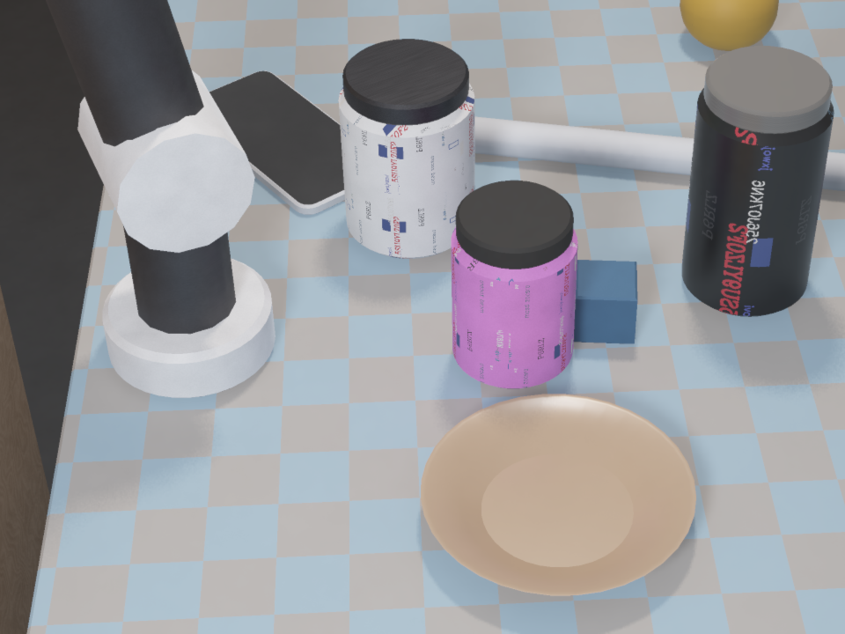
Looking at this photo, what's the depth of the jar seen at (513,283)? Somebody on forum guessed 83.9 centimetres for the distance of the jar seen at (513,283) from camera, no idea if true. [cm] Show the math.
True size ≈ 12.1 cm
Edge pixels: (514, 180), (514, 388)
Apparent size = 388 - 180 = 208 px
Focal length ≈ 1760 px
Depth = focal length × true size / apparent size = 1760 × 12.1 / 208 = 102.4 cm
